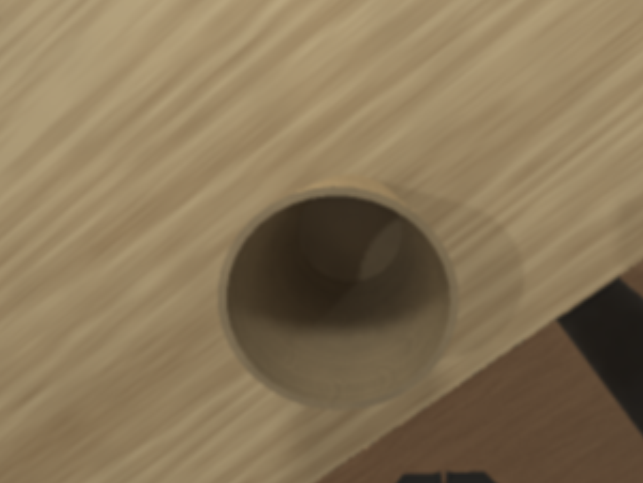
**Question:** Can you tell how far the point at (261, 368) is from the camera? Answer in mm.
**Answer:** about 208 millimeters

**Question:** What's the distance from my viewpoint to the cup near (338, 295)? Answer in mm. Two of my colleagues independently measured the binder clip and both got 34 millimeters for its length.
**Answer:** about 277 millimeters

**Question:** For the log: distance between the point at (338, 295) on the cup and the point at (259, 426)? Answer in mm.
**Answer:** about 104 millimeters

